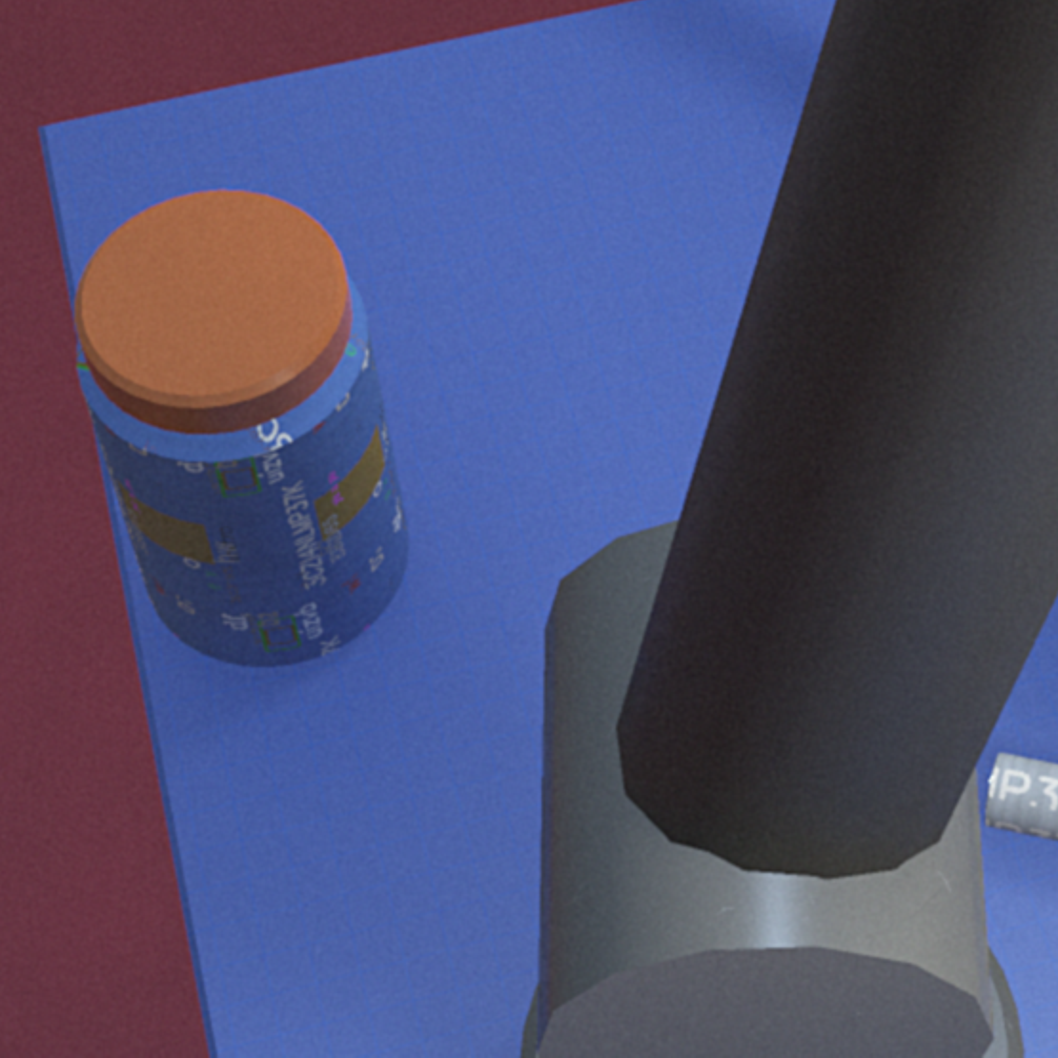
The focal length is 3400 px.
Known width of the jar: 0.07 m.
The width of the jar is 0.07 m.
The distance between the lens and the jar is 0.83 m.
